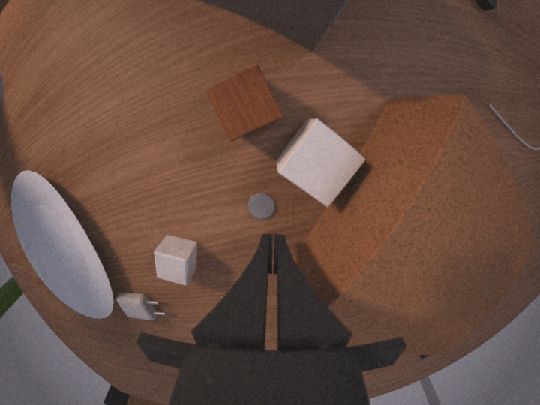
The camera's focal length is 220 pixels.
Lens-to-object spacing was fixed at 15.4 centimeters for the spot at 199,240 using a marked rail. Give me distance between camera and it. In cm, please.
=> 15.4 centimeters
